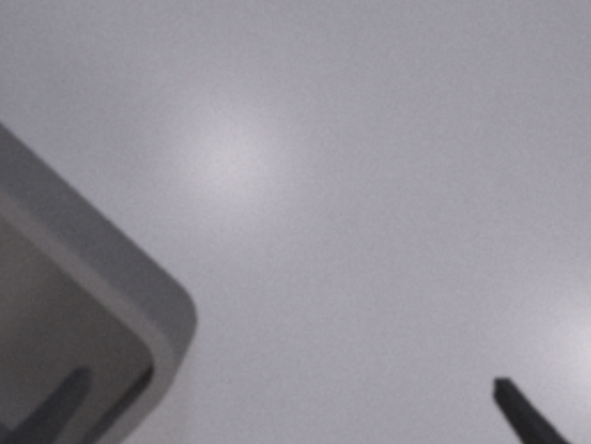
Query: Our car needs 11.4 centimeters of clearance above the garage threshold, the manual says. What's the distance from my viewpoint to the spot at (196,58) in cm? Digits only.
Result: 21.2
